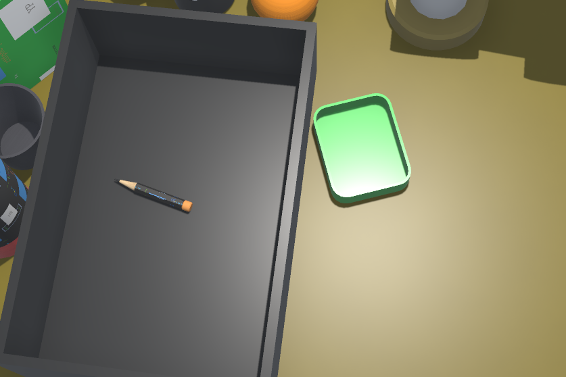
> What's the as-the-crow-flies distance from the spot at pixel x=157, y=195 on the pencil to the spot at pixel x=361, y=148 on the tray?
They're about 23cm apart.
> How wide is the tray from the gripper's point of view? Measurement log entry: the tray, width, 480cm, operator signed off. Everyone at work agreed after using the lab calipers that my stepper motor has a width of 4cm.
That 480cm doesn't fit this picture. I'd estimate 9cm.
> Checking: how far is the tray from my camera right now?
110cm or so.
